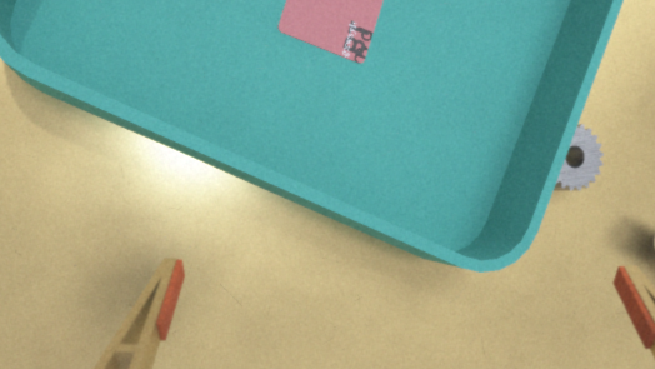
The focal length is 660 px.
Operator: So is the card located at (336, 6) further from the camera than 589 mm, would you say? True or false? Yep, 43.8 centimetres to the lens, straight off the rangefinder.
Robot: false
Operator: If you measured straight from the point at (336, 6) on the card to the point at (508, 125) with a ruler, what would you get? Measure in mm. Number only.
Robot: 150
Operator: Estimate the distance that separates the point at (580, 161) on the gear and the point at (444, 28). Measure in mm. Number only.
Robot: 137
